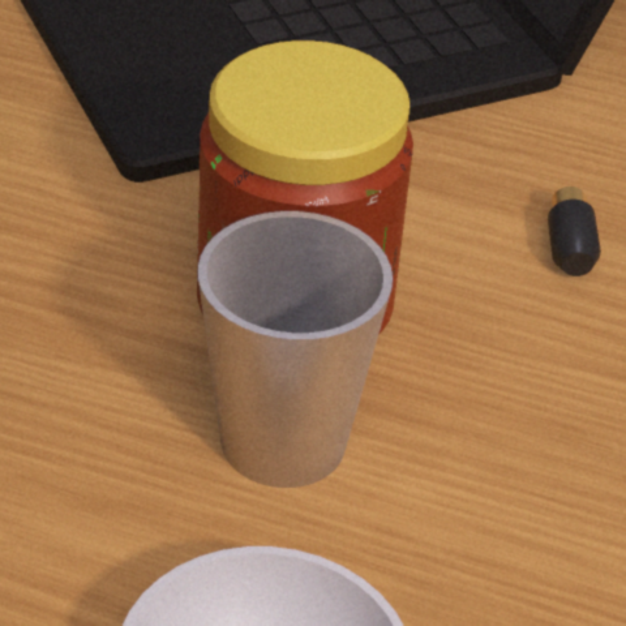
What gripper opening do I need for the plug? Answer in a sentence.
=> The plug has a width of 0.8 inches.
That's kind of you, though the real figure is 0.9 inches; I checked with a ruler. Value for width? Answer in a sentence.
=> Edge to edge, the plug spans 0.9 inches.
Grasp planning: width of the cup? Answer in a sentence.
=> For the cup, the width is 2.7 inches.
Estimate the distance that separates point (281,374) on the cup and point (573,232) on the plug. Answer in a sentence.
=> Measured in 3D, the distance from point (281,374) on the cup to point (573,232) on the plug is 8.7 inches.
